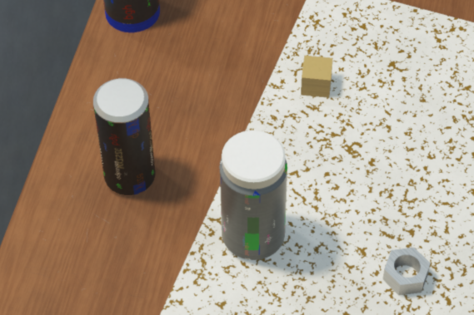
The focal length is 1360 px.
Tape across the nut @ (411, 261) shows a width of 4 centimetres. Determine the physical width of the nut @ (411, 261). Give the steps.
Physical size = 4.0 cm (given)
Answer: 4.0 cm
